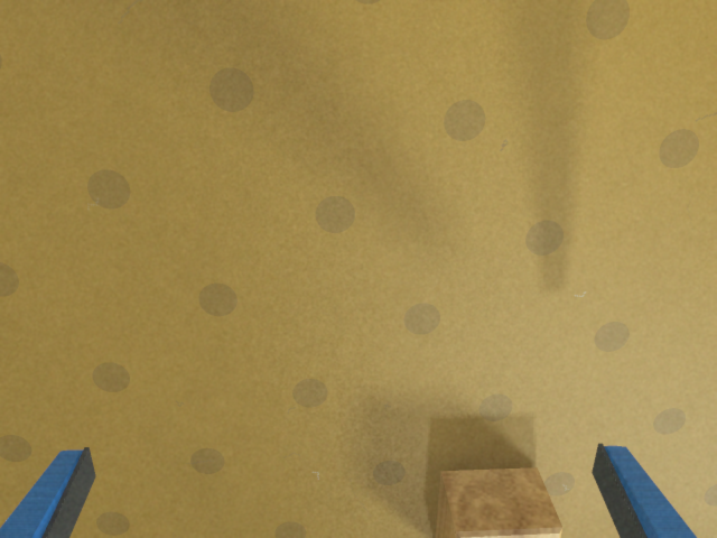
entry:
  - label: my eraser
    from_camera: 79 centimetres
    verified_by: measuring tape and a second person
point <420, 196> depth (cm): 11.7
